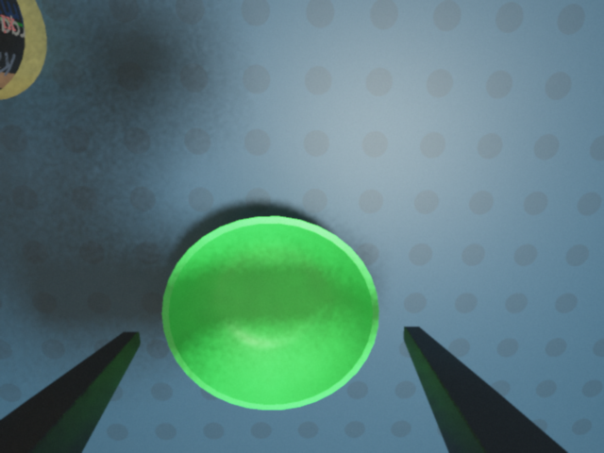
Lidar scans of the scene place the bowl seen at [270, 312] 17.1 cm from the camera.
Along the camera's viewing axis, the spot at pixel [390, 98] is 15 cm out.
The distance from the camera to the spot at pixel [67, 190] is 15.6 cm.
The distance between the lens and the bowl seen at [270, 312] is 17.1 cm.
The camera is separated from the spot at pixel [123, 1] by 13.8 cm.
